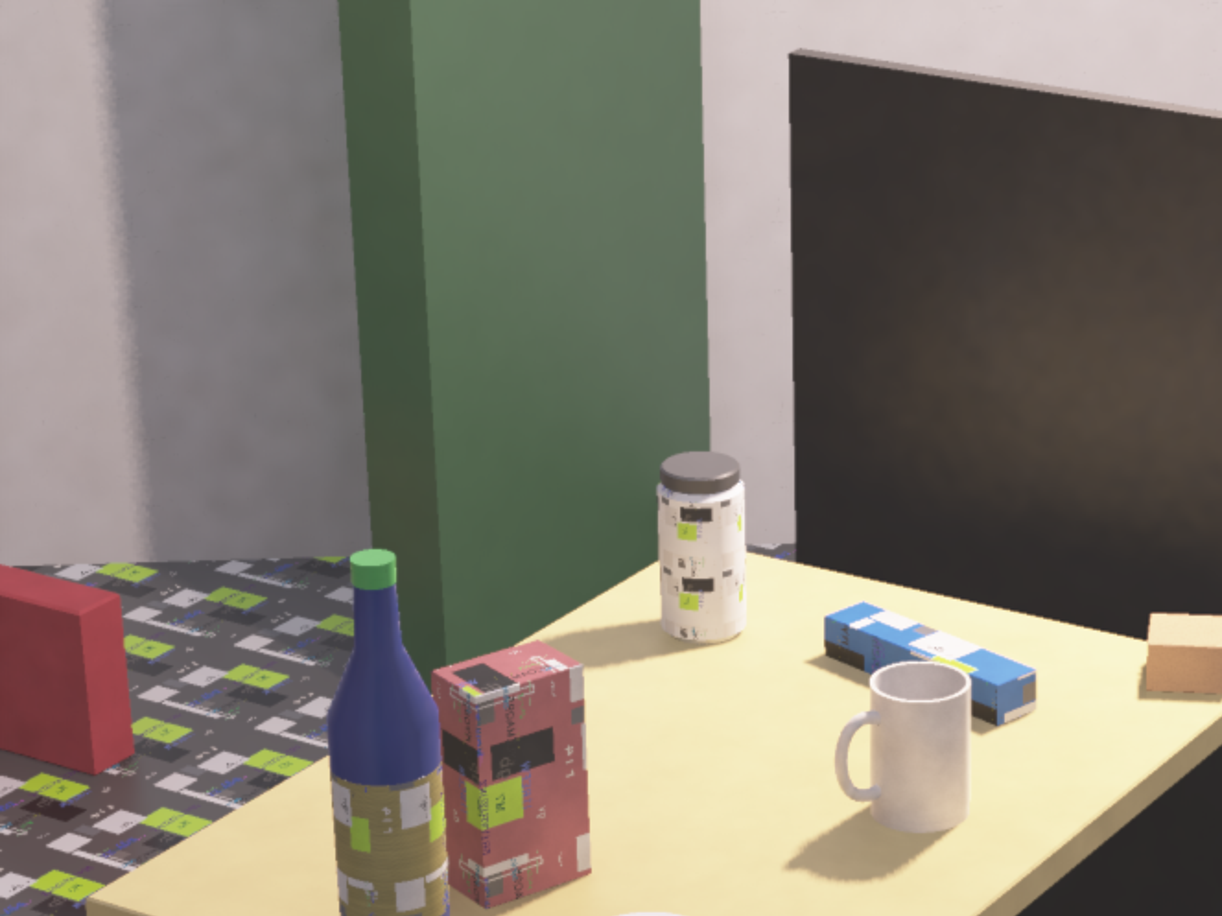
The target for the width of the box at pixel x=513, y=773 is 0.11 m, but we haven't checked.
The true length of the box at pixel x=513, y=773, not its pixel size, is 0.18 m.
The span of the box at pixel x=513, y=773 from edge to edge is 0.1 m.
